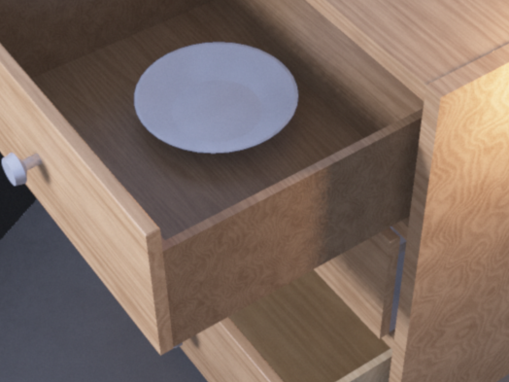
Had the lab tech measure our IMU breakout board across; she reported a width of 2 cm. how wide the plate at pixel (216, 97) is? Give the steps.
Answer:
Depth ~ 110.8 cm
Edges: (134, 97), (297, 97)
Apparent size = 297 - 134 = 163 px
Focal length ~ 1180 px
Real size = depth * apparent size / focal length = 110.8 * 163 / 1180 = 15.3 cm
